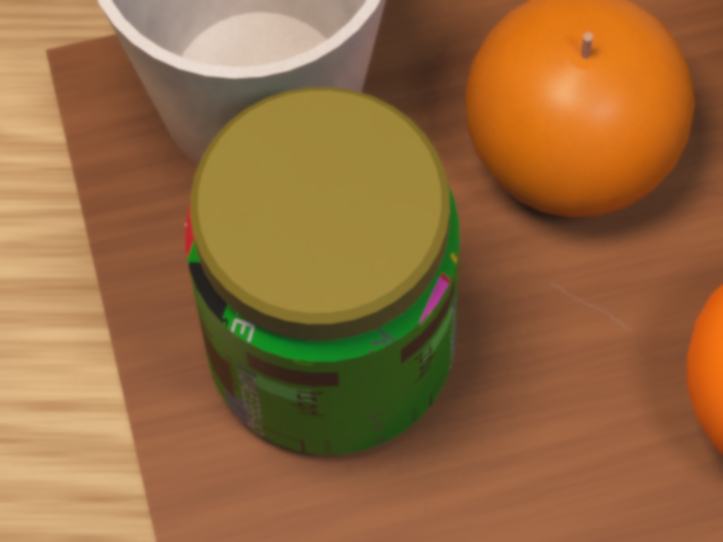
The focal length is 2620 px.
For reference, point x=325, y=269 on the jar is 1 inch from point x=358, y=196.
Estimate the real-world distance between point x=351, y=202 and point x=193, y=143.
4.8 inches
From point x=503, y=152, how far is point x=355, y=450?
4.3 inches
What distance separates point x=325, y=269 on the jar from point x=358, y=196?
1 inch
